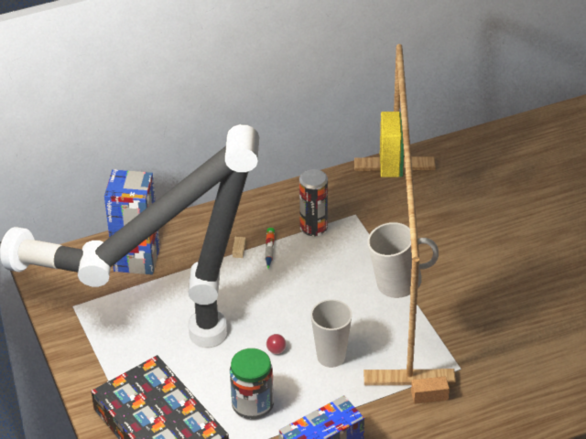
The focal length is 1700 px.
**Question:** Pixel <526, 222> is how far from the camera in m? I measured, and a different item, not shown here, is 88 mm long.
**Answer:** Approximately 3.26 metres.

